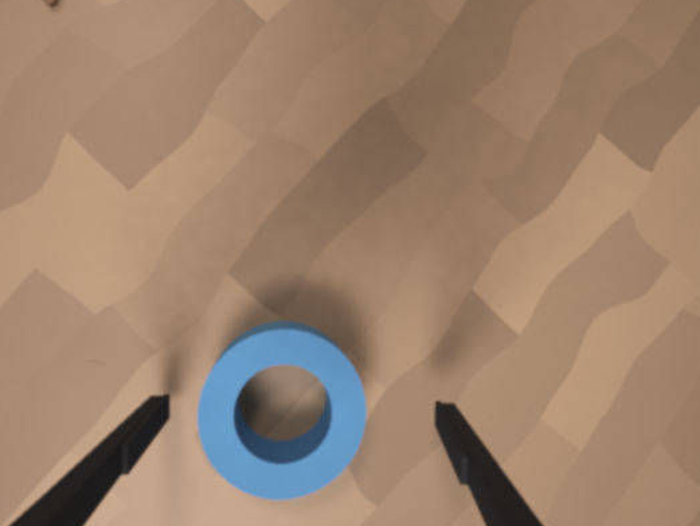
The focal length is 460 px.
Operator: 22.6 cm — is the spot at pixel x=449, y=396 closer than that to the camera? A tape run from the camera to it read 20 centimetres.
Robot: yes
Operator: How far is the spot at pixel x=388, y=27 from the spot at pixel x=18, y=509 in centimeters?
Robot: approximately 24.1 cm
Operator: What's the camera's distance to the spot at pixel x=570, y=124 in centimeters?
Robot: approximately 20.7 cm
